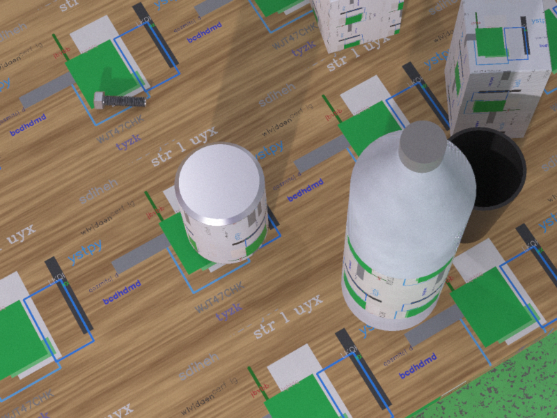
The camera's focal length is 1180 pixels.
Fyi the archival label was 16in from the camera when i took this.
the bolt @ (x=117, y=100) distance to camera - 43.3in
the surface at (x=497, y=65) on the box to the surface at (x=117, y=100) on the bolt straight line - 14in
